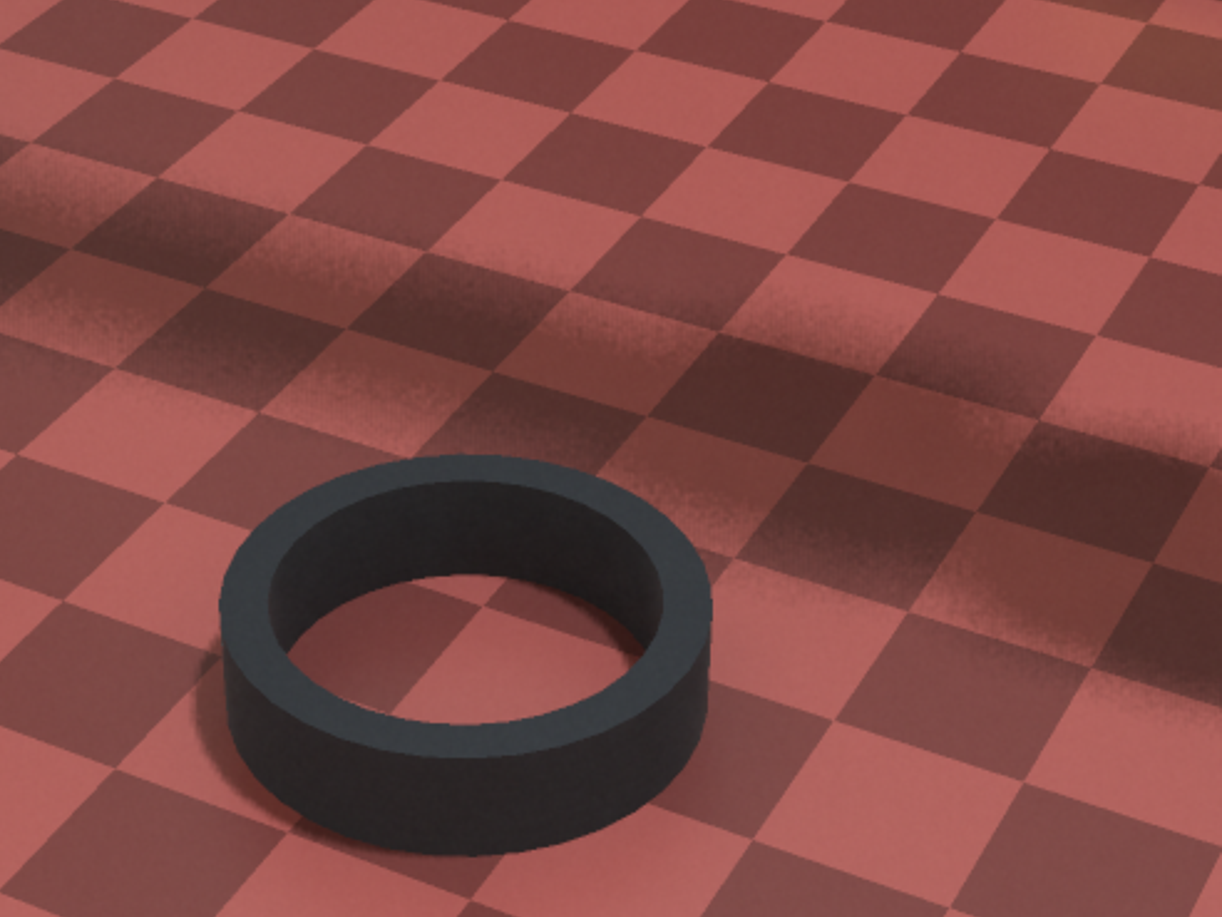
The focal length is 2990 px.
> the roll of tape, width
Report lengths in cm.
9.1 cm.
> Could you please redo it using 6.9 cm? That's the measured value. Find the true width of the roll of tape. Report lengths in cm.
6.9 cm.
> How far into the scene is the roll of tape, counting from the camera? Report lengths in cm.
40.9 cm.
